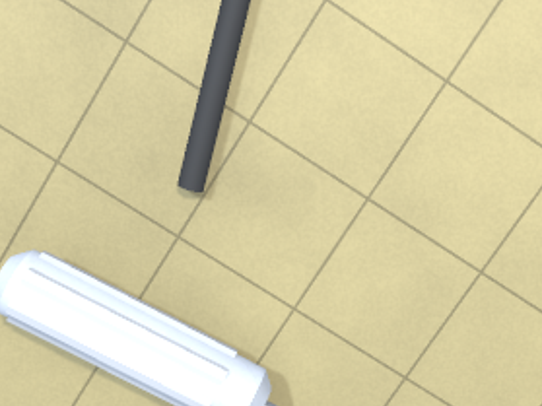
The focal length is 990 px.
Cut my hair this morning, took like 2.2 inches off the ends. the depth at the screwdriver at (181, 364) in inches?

7.9 inches

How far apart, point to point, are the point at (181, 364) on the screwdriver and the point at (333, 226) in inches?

1.6 inches

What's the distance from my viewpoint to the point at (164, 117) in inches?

8.1 inches

